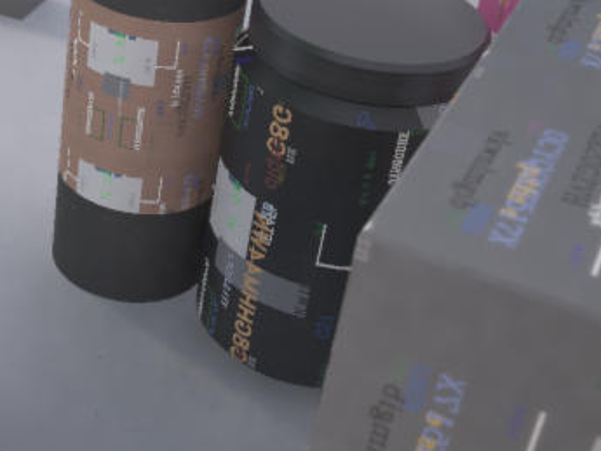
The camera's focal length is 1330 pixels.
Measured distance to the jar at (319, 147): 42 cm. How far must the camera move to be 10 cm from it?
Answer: 32 cm.
